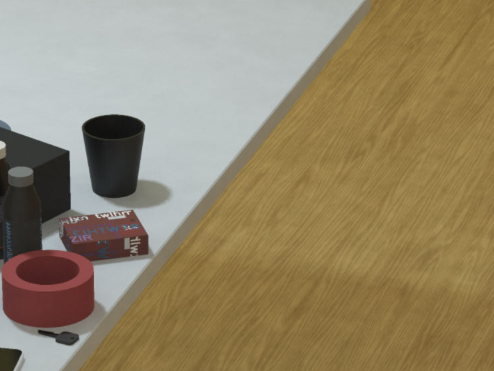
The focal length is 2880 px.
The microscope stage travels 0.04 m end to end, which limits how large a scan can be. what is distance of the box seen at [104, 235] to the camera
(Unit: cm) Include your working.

Physical size ≈ 10.4 cm
Edges: (62, 241), (145, 231)
Size in the image = √((145 - 62)² + (241 - 231)²) = 84 px
Distance = focal length · physical size / size in the image = 2880 · 10.4 / 84 = 356.6 cm
